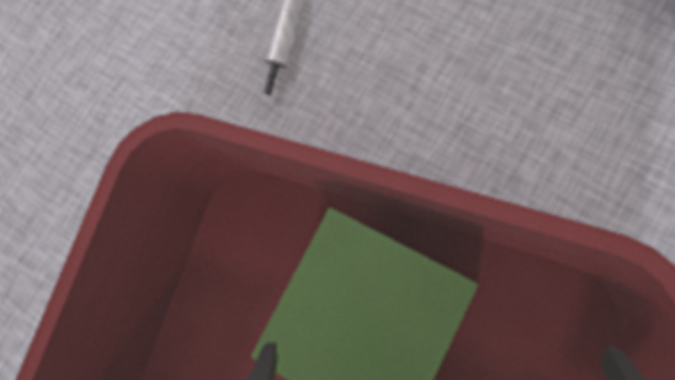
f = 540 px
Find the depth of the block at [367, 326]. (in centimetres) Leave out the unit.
15.3
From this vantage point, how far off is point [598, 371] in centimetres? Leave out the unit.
17.9
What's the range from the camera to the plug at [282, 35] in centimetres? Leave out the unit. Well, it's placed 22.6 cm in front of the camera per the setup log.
22.6
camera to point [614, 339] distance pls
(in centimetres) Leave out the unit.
18
